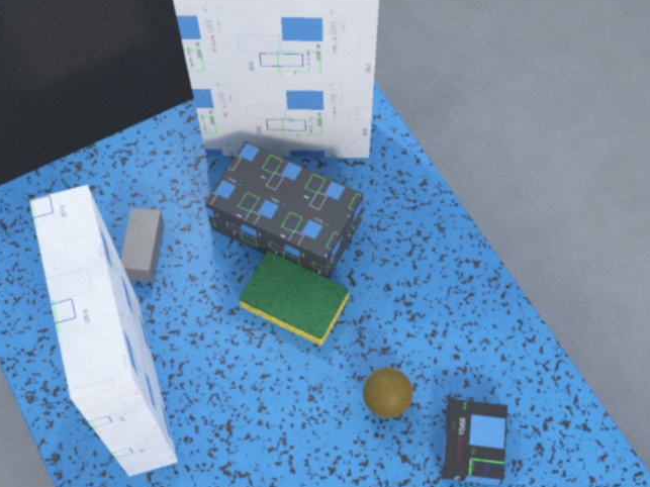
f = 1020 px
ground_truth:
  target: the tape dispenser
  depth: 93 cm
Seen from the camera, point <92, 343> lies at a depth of 89 cm.
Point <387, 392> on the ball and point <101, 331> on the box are 35 cm apart.
